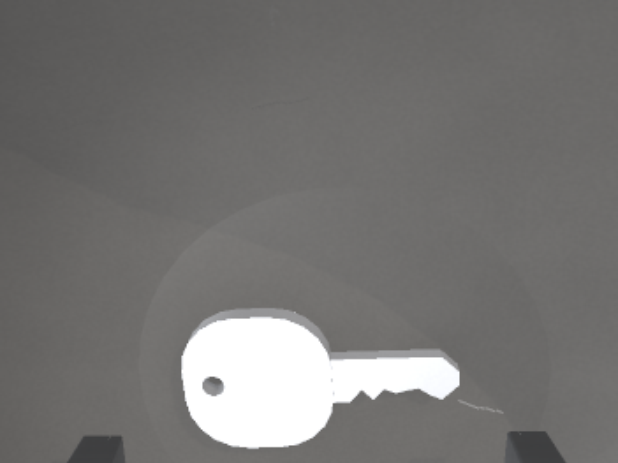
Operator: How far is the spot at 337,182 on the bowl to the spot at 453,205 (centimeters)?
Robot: Approximately 1.9 centimeters.
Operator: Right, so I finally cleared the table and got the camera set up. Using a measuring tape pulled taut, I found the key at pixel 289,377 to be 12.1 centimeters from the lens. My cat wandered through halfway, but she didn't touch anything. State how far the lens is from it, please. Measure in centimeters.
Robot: 12.1 centimeters.
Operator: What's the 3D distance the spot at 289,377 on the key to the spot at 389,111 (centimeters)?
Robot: Approximately 4.9 centimeters.
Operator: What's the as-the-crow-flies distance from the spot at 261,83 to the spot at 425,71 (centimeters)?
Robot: Approximately 2.4 centimeters.
